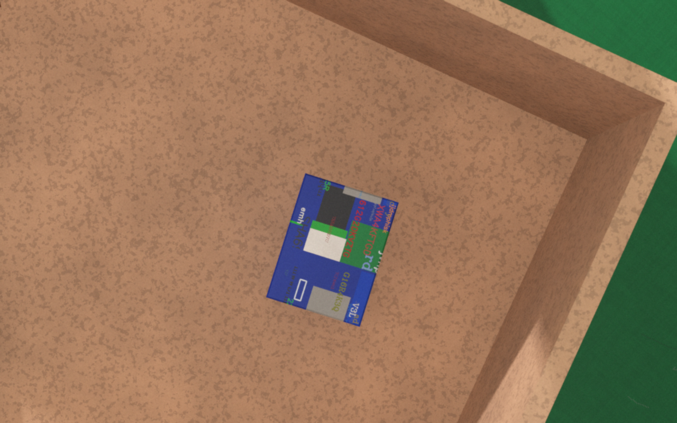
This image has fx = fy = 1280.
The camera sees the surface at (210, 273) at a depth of 0.7 m.
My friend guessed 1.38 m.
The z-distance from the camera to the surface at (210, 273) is 0.7 m.
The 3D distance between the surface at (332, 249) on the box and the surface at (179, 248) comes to 0.1 m.
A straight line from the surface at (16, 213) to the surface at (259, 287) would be 0.14 m long.
